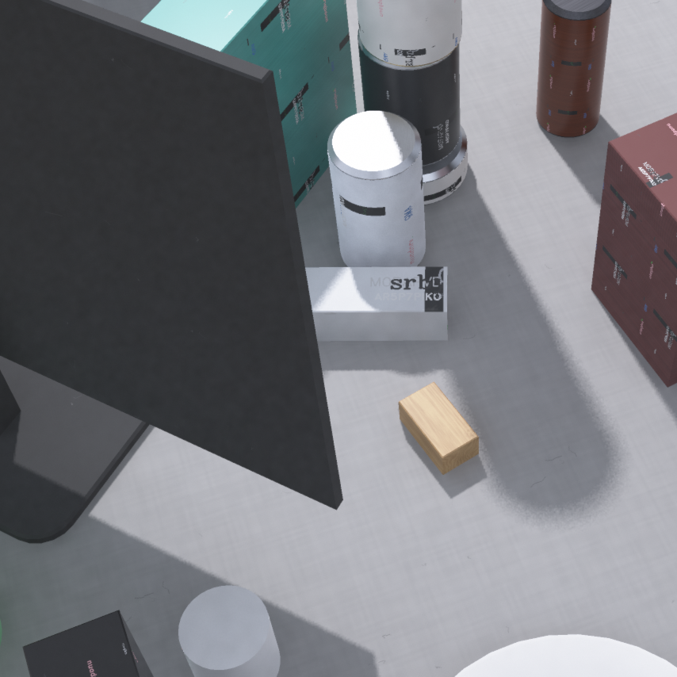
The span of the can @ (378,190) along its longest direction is 4.6 inches.
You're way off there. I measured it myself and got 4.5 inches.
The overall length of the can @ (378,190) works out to 4.5 inches.
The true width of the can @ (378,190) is 2.5 inches.
